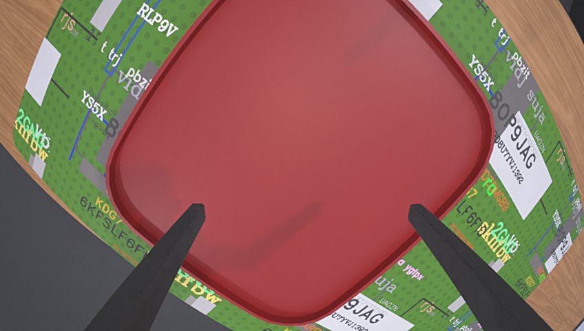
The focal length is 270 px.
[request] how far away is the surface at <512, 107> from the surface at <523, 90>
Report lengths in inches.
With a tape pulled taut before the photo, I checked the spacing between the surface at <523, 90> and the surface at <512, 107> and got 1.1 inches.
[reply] I'll go with the given 1.1 inches.
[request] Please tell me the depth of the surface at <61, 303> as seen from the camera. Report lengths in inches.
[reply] 61.8 inches.
